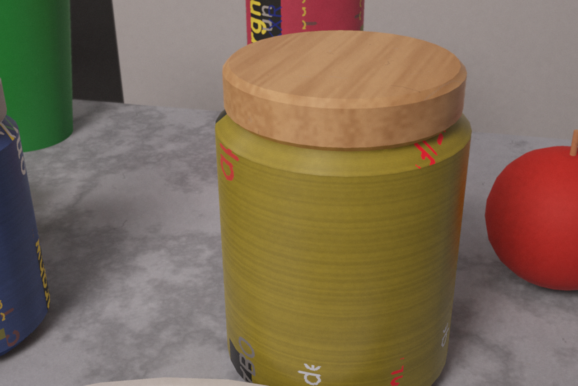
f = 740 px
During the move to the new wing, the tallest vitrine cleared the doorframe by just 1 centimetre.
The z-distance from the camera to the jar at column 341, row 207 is 20.2 centimetres.
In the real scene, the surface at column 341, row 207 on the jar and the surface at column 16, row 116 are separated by 28.7 centimetres, point to point.
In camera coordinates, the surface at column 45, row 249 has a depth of 34 centimetres.
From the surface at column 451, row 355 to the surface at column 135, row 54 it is 66.4 centimetres.
